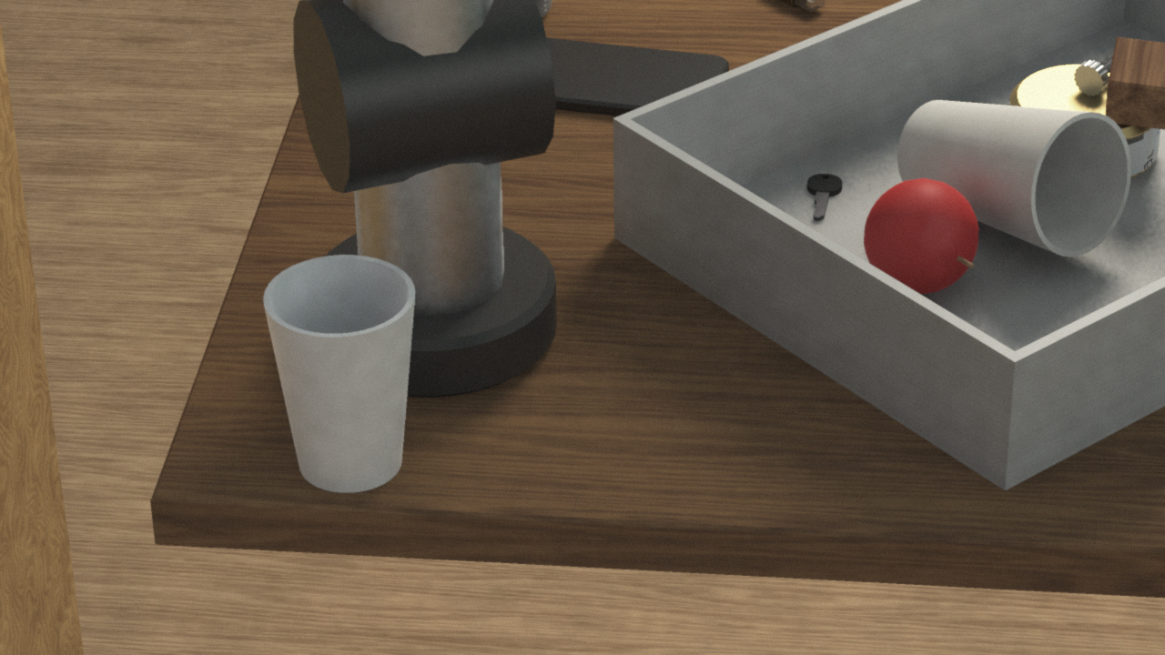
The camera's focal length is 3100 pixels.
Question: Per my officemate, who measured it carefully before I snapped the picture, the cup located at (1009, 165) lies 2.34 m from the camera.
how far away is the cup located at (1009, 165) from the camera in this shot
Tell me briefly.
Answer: Depth: 2.34 m.

